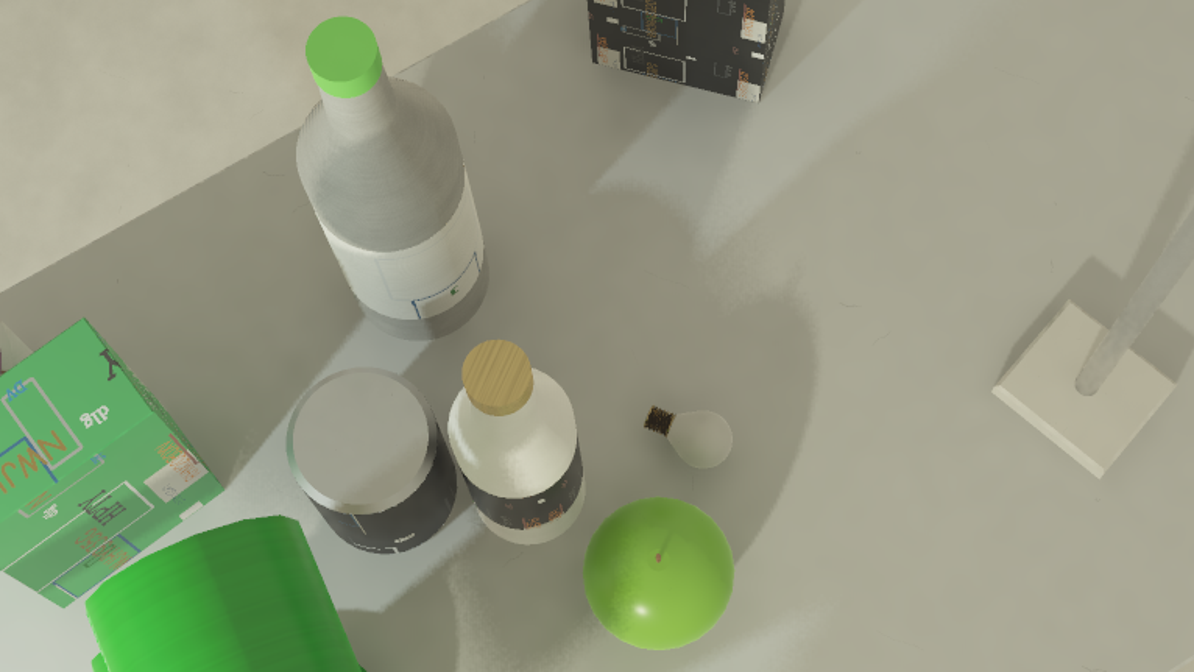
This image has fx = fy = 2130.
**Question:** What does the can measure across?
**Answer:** ~0.071 m.

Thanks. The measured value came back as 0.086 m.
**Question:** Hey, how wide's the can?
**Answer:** 0.086 m.

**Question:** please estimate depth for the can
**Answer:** ~1.249 m.

